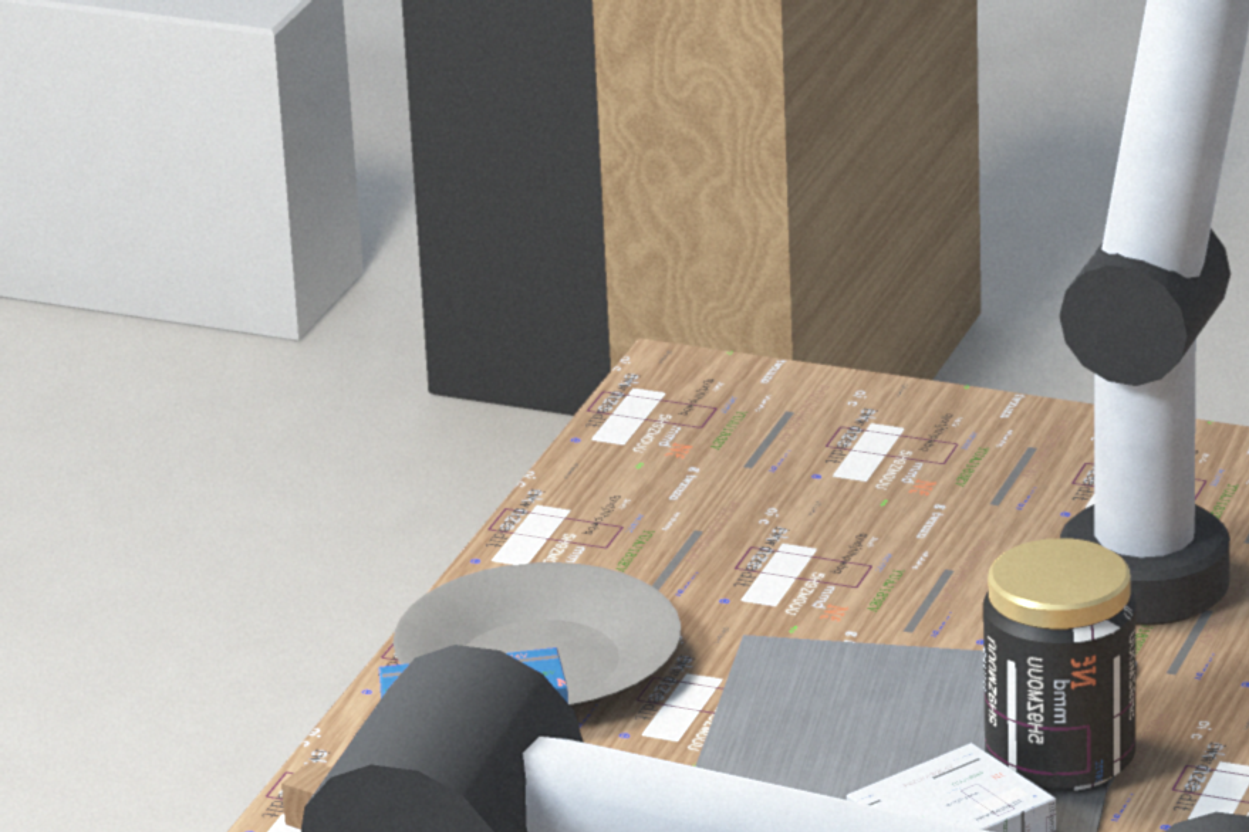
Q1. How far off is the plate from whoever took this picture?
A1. 3.12 meters from the camera.

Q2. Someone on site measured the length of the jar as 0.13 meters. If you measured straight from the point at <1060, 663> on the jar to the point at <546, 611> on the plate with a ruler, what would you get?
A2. I get 0.35 meters.

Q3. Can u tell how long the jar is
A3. 0.13 meters end to end.

